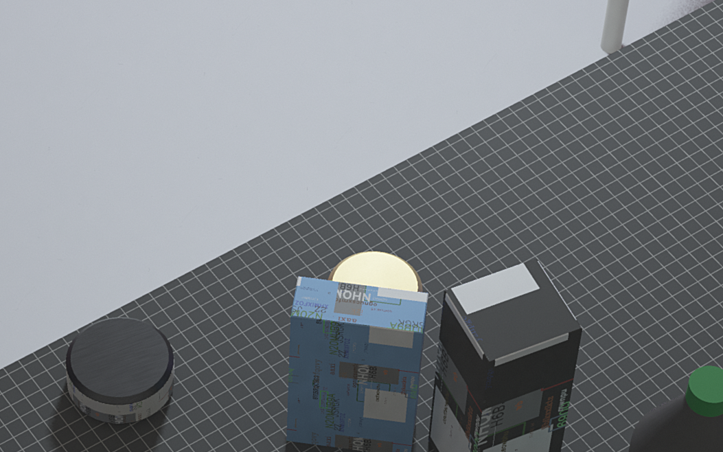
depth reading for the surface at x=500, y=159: 2.3 metres
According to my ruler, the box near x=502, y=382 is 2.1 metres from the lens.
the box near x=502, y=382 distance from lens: 2.1 metres
